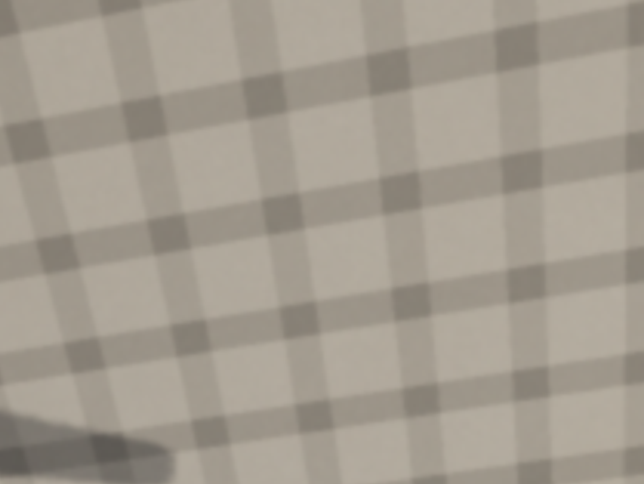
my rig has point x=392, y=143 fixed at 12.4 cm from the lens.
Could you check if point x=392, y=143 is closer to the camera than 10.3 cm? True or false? false
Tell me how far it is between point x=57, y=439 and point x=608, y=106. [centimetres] 9.5 cm
